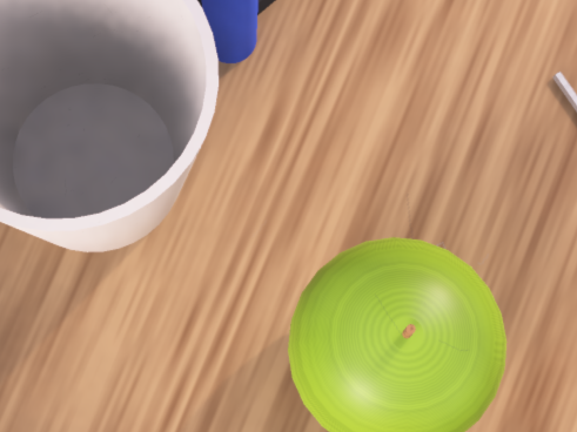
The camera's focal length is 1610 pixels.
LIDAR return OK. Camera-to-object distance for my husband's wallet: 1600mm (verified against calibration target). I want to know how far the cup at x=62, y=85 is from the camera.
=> The cup at x=62, y=85 has a depth from the camera of 487mm.
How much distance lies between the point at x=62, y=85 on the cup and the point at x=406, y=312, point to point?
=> Between the point at x=62, y=85 on the cup and the point at x=406, y=312, the distance is 133mm.
